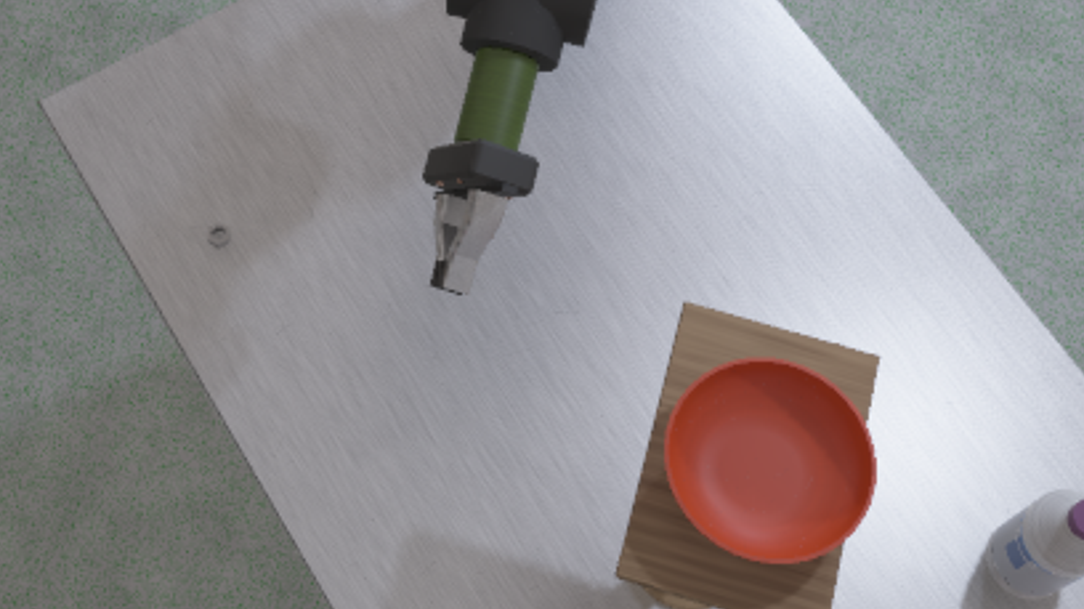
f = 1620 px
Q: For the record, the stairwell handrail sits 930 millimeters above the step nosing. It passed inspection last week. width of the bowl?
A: 138 millimeters
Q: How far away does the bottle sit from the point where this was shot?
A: 1246 millimeters
